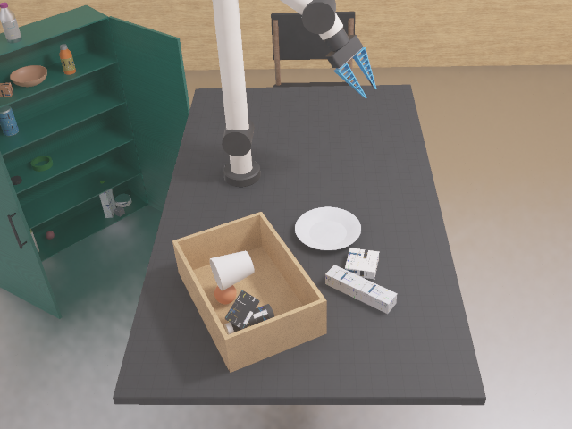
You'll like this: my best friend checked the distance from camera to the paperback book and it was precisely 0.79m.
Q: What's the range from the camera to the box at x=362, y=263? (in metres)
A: 1.81
